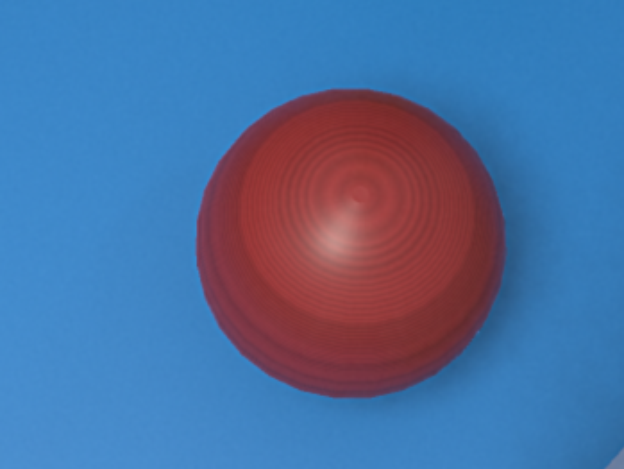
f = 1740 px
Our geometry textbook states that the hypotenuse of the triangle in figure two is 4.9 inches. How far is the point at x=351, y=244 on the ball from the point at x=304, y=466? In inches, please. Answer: 2.2
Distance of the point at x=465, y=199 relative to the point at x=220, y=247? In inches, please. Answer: 1.5
